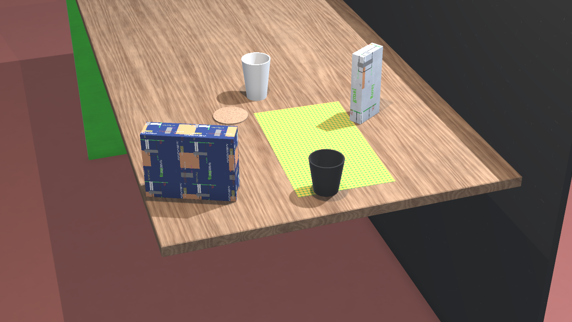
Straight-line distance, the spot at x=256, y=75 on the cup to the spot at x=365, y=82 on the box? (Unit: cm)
approximately 31 cm
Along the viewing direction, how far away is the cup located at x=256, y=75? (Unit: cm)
approximately 241 cm
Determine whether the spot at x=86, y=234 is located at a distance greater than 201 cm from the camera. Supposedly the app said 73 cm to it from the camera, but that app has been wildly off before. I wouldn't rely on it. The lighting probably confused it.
yes
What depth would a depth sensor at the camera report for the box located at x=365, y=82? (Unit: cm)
approximately 229 cm
